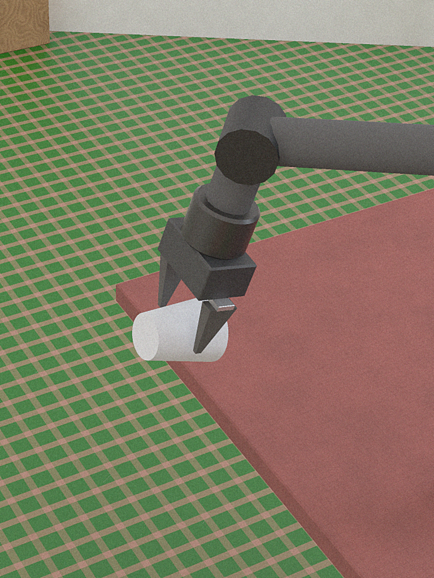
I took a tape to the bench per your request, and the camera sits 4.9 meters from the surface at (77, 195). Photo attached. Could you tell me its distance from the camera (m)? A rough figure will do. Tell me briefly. Relative to the camera, the surface at (77, 195) sits at a depth of 4.9 meters.
